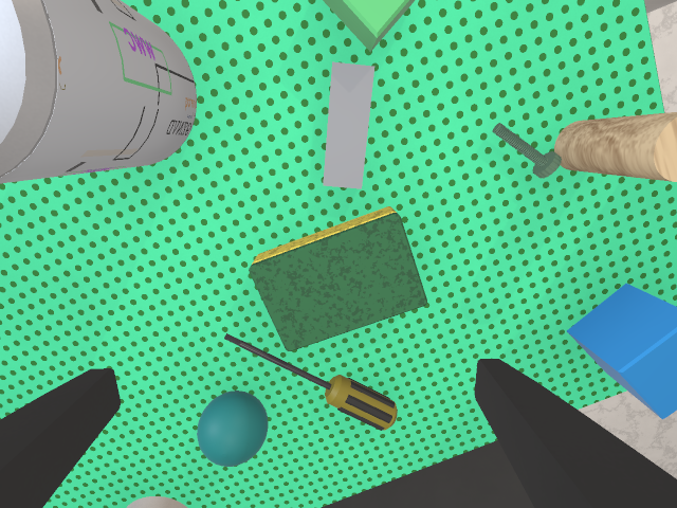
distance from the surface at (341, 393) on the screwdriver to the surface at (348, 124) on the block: 15.8 cm
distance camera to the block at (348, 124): 18.4 cm
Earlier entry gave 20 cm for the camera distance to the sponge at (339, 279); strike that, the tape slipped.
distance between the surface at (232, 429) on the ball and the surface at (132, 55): 18.9 cm
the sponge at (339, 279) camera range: 19.5 cm
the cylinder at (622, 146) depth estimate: 15.6 cm
